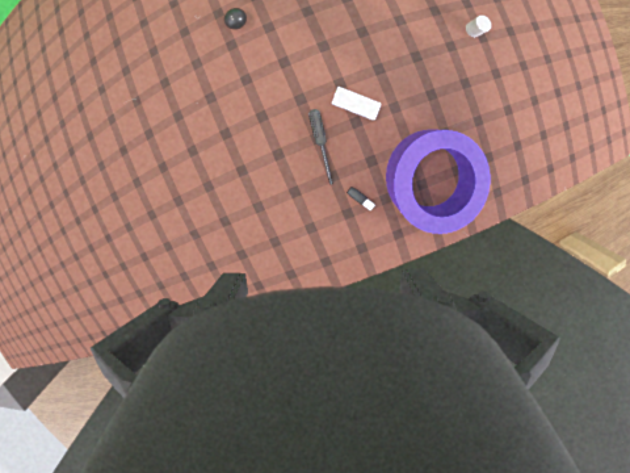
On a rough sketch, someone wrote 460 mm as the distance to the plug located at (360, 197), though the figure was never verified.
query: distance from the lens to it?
Somewhere near 358 mm.

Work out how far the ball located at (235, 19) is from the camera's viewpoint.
I'd say 277 mm.

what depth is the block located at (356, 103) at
Looks like 314 mm.

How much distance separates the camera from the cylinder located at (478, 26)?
I'd say 261 mm.

